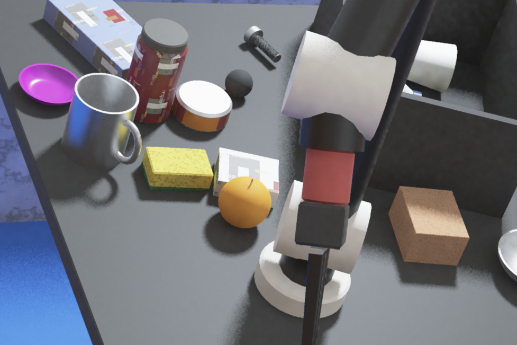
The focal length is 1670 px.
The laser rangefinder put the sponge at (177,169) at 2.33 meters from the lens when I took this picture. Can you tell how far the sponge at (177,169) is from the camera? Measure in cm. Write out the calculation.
Depth ≈ 233.0 cm (as stated)
No estimate is needed, so the answer is 233.0 cm.
